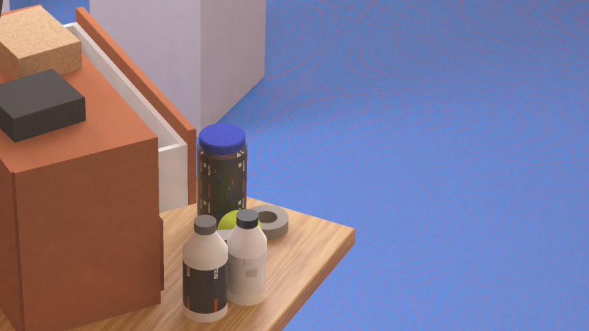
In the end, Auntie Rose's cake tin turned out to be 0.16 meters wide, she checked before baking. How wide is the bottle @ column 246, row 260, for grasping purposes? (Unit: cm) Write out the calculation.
Depth: about 266.9 cm
Endpoints: (228, 257), (266, 257)
Apparent size = 266 - 228 = 38 px
Focal length: about 1960 px
True size = depth * apparent size / focal length = 266.9 * 38 / 1960 = 5.2 cm
